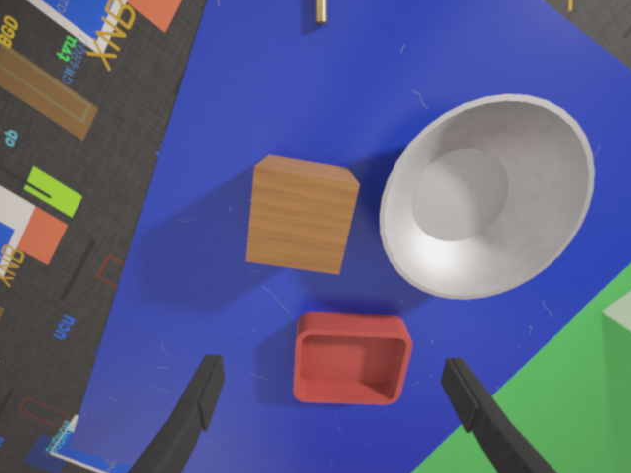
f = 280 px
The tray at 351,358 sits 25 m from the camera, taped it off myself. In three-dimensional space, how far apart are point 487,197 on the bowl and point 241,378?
25.2 centimeters.
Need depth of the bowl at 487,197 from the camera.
19.5 centimeters.
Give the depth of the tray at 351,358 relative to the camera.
25 m can't be right. It looks like about 25 centimeters.
